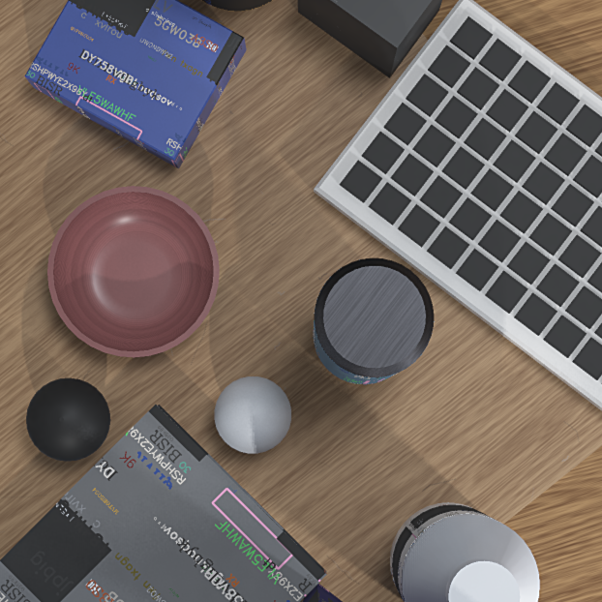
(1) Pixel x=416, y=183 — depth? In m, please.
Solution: 0.777 m
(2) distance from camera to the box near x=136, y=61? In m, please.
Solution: 0.771 m
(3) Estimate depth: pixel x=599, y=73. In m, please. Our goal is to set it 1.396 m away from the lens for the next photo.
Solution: 0.799 m
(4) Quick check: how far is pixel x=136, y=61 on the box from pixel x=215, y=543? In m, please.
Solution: 0.251 m
